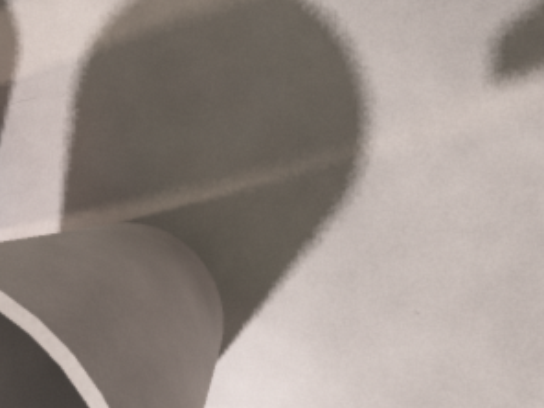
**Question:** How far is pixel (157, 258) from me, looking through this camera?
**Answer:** It's 176 mm away.

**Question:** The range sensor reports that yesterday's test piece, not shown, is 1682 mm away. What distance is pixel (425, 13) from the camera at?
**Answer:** The depth is 193 mm.

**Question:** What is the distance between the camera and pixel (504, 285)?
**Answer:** It's about 201 mm away.

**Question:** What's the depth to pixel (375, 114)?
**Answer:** Roughly 199 mm.

